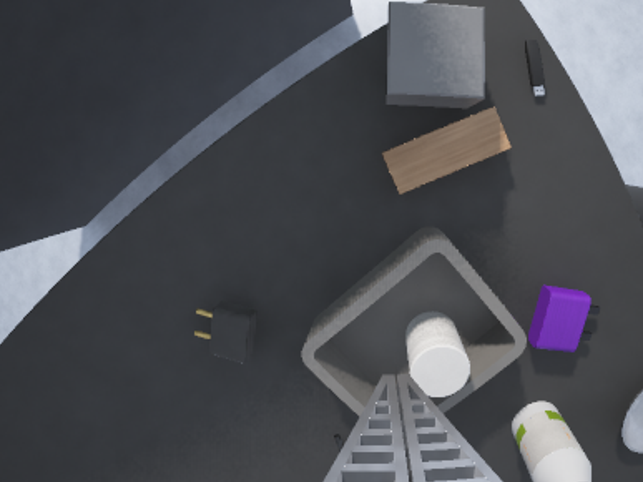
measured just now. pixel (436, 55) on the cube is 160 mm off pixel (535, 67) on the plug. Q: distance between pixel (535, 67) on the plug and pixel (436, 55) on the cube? 160 mm
